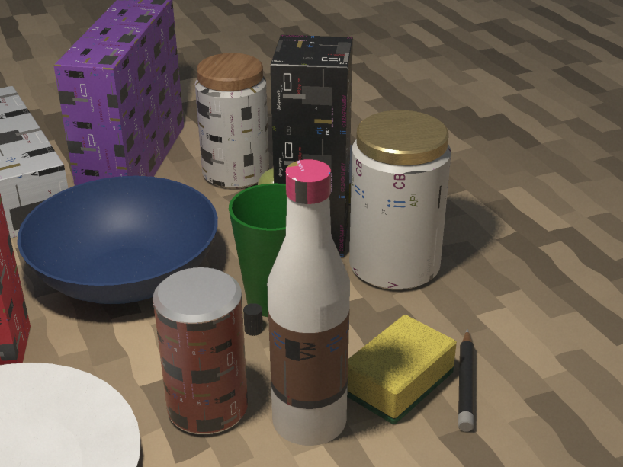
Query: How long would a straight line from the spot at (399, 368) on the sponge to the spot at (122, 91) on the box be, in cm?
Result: 41.5 cm
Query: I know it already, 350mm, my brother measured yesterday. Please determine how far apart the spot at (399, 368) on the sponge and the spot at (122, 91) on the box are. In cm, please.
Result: 35 cm
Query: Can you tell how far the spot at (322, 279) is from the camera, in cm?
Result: 54 cm
